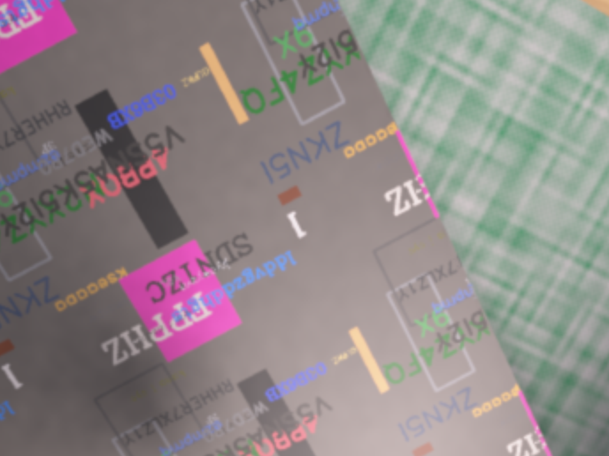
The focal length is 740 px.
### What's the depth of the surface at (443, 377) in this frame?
15.9cm

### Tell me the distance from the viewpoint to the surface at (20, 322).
14.3cm

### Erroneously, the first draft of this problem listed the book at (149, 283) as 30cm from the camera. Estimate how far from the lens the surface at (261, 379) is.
15.3cm

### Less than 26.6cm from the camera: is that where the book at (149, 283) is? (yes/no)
yes

